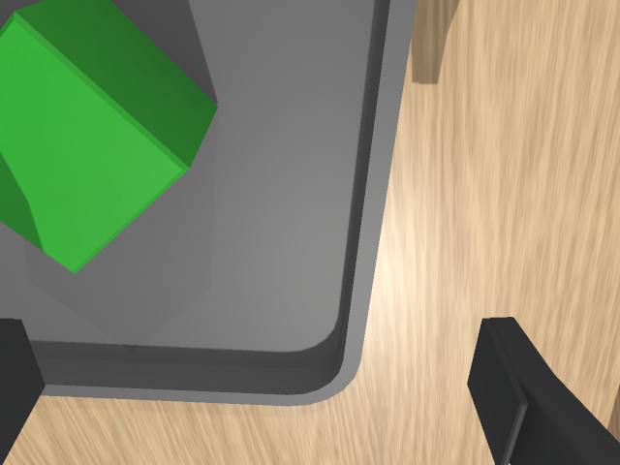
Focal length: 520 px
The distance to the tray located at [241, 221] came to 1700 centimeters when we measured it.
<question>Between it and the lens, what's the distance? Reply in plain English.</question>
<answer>Roughly 16.6 centimeters. The 1700 centimeters figure must have the wrong number or unit.</answer>
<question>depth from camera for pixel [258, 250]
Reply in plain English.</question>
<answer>Estimated at 17.1 centimeters.</answer>
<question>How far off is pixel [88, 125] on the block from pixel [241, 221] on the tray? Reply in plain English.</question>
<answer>Looks like 6.7 centimeters.</answer>
